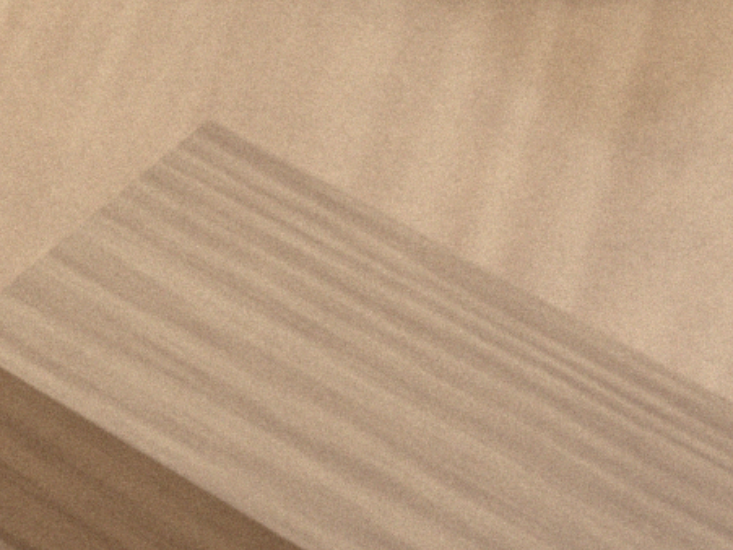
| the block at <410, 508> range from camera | 27.9cm |
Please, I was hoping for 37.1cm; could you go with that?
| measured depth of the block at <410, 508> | 27.9cm |
